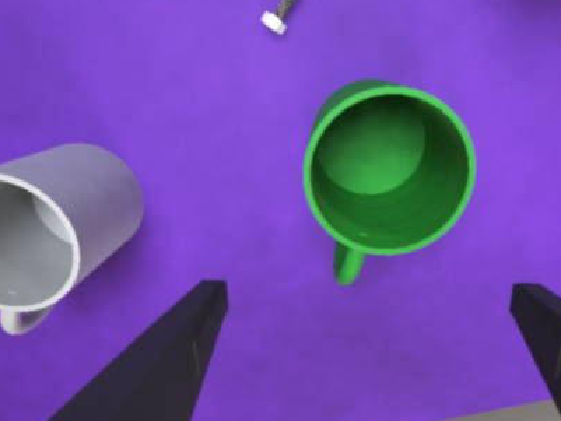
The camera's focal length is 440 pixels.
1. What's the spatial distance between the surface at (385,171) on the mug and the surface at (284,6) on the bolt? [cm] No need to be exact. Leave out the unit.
12
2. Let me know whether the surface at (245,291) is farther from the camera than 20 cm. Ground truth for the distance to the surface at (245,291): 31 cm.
Yes
